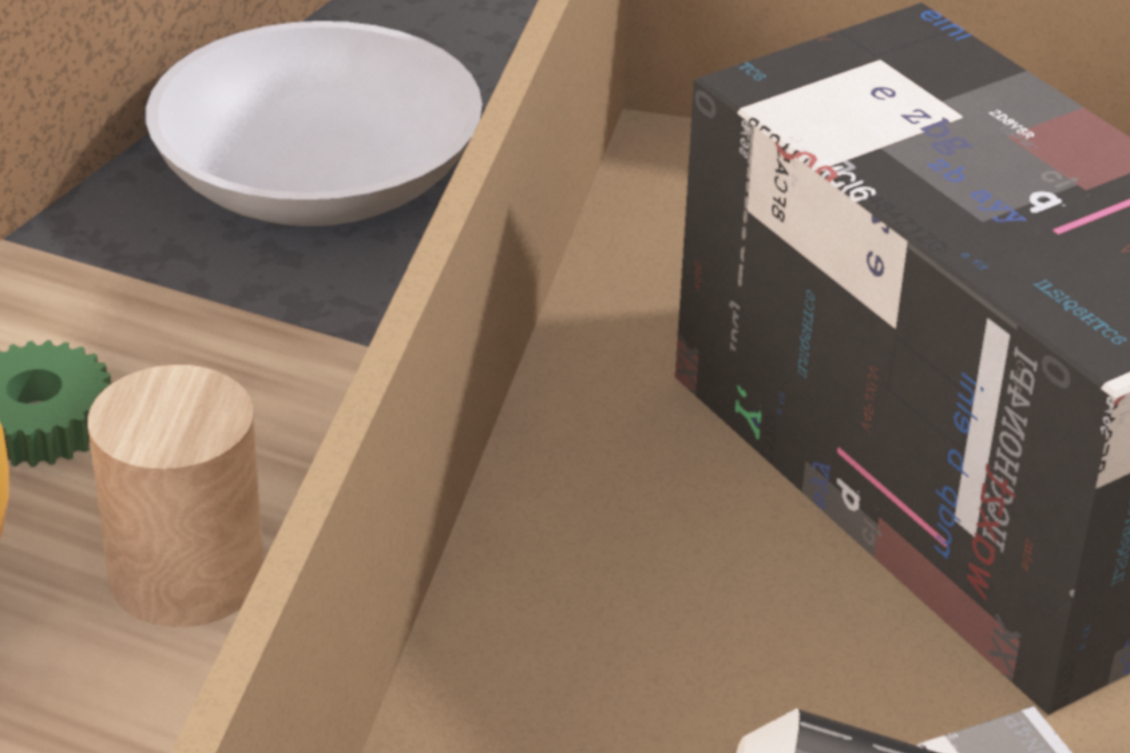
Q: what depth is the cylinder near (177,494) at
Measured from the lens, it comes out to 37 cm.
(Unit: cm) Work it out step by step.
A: Distance = 37.0 cm (from the question)
There's nothing to calculate: the depth is 37.0 cm.
